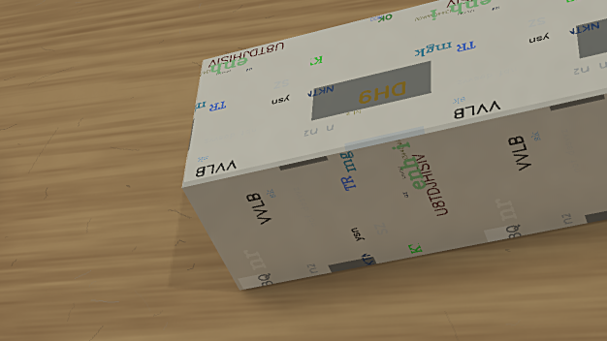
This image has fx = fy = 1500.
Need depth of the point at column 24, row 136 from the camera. 0.448 m
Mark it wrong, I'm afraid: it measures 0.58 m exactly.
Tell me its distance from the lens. 0.58 m
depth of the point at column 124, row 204 0.528 m
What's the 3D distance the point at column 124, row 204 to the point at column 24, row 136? 0.074 m
